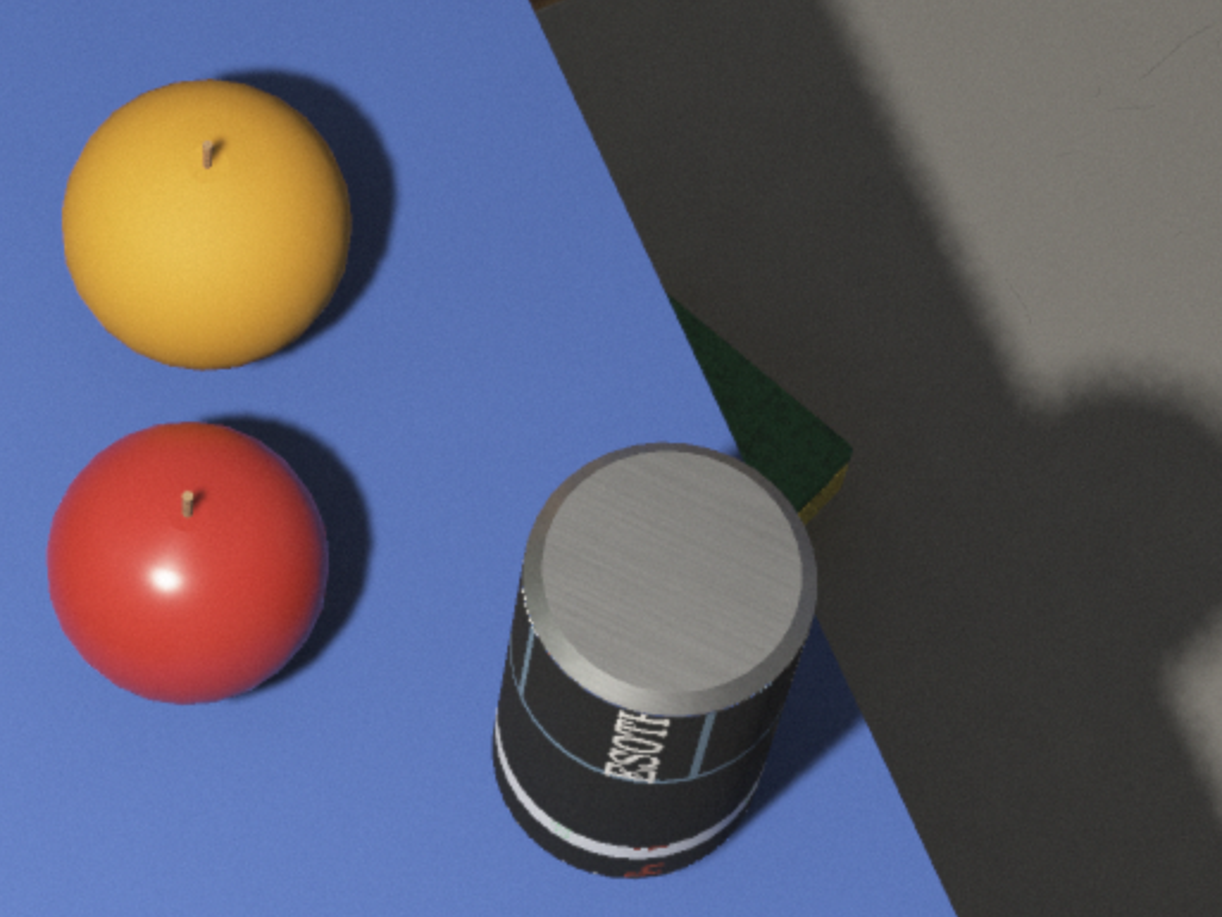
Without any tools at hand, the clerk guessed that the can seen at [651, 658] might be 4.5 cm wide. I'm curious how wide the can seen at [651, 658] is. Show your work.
Depth: about 110.2 cm
Opposite edges: (511, 633), (789, 688)
Size in pixels = sqrt((789 - 511)^2 + (688 - 633)^2) = 283 px
Focal length: about 4940 px
True size = depth * size in pixels / focal length = 110.2 * 283 / 4940 = 6.3 cm
